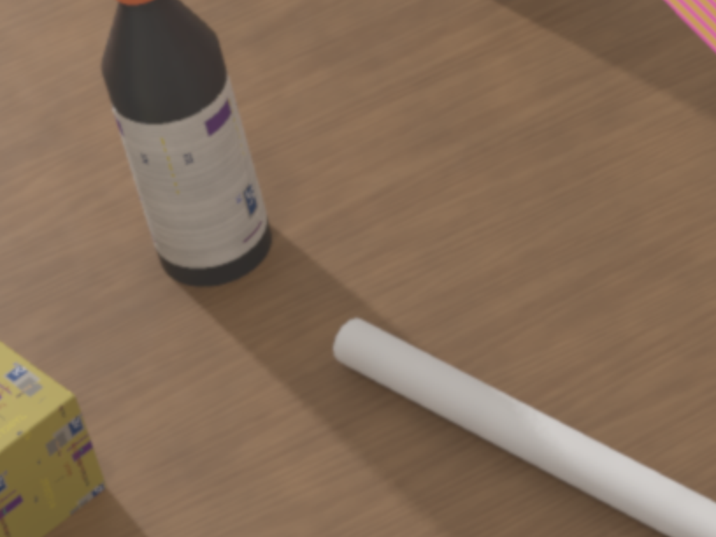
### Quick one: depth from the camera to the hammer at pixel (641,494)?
5.5 feet

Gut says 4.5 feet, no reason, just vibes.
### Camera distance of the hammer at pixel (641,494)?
5.5 feet

